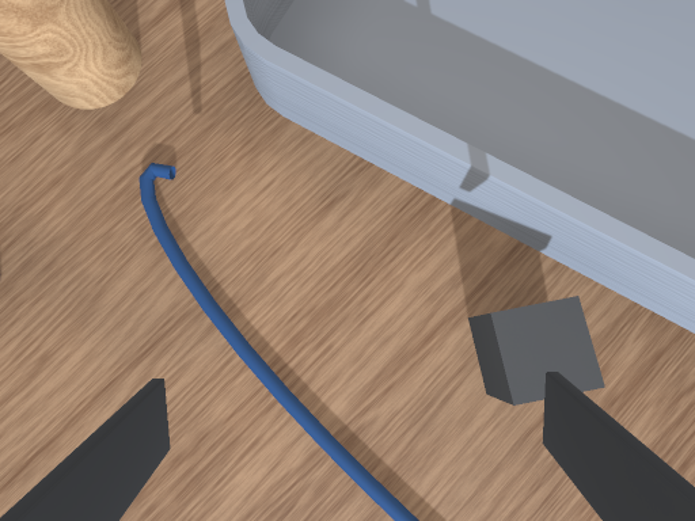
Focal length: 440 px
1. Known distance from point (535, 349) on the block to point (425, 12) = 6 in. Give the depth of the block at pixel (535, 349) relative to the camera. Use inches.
5.6 in.
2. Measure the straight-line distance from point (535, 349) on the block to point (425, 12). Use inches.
6 in.
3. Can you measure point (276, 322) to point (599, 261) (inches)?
4.9 in.
